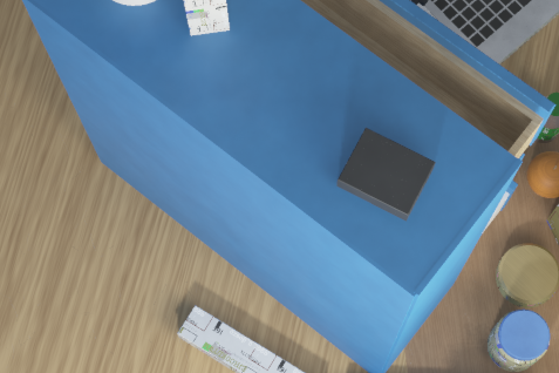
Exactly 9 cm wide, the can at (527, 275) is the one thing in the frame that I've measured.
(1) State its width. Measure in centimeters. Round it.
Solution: 9
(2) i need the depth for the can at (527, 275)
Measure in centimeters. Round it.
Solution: 187
